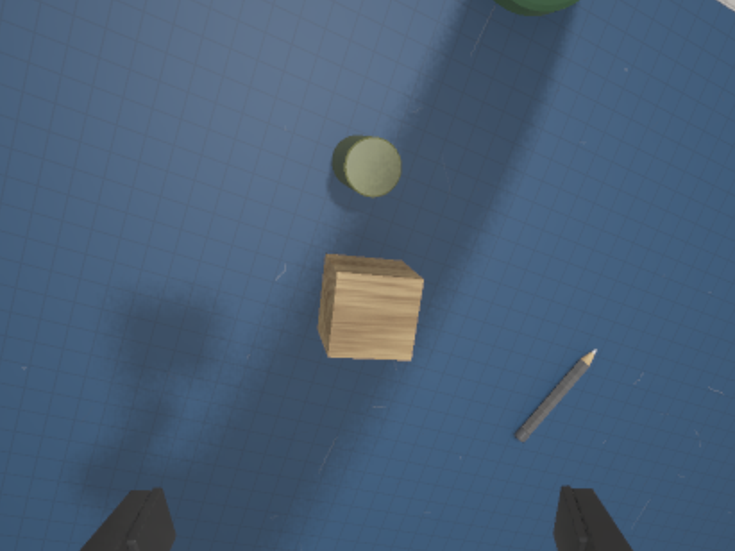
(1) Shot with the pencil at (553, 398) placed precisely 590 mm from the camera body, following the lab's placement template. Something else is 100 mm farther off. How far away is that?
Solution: 690 mm
